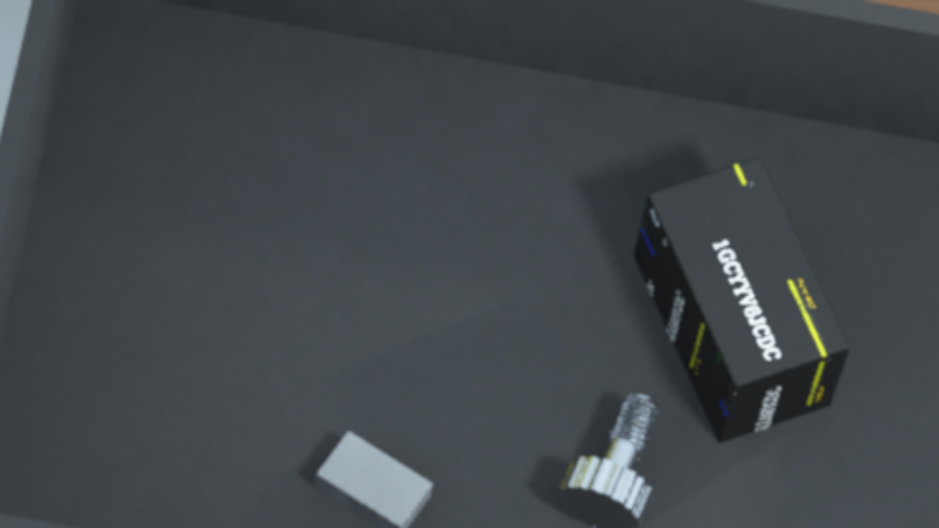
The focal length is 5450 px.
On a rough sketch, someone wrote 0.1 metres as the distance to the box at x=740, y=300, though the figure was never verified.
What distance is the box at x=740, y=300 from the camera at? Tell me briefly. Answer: Estimated at 2.9 metres.
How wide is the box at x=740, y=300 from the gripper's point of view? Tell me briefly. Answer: Roughly 0.08 metres.
